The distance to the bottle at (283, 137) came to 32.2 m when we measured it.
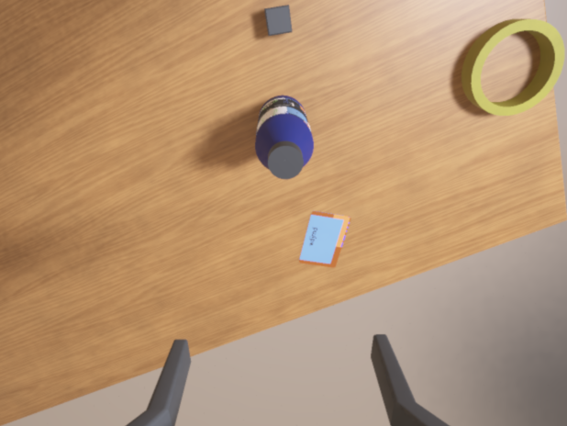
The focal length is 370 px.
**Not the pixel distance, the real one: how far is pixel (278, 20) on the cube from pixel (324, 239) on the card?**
27.6 centimetres.

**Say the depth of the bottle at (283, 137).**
Roughly 32.2 centimetres. The 32.2 m figure must have the wrong number or unit.

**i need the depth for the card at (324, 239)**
51.3 centimetres.

